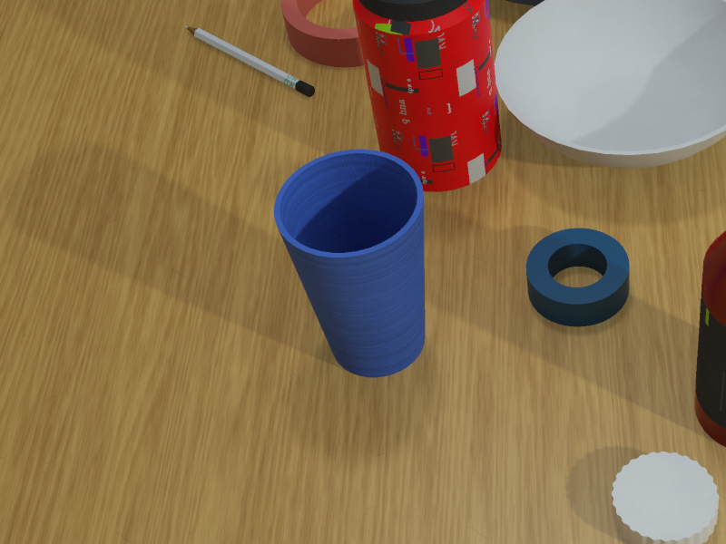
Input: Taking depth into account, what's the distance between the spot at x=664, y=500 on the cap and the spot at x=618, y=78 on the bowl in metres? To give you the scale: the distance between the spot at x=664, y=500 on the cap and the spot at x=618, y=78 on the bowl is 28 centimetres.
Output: 0.28 m
